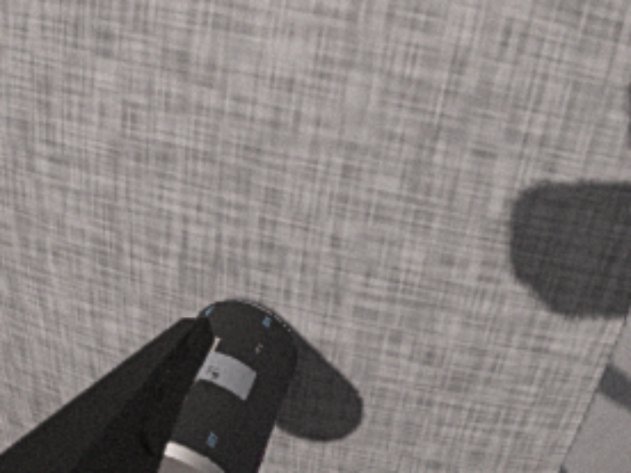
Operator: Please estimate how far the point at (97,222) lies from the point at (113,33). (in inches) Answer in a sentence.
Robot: Measured in 3D, the distance from the point at (97,222) to the point at (113,33) is 4.5 inches.
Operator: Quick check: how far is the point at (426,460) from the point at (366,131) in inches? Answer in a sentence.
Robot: From the point at (426,460) to the point at (366,131) it is 8.8 inches.
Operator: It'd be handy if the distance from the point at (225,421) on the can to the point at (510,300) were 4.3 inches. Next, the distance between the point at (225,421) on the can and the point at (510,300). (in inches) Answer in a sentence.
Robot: A straight line from the point at (225,421) on the can to the point at (510,300) would be 6.3 inches long.
